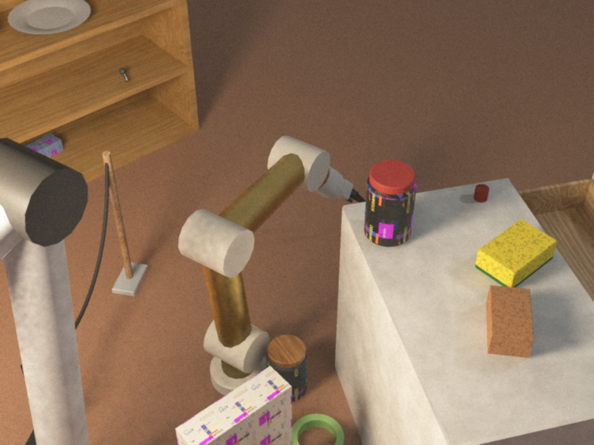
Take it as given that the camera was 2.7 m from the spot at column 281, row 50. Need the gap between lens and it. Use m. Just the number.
2.7
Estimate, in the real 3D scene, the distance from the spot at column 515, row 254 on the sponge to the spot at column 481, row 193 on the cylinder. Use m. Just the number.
0.17
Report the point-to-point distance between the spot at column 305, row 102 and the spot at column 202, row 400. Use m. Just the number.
1.08
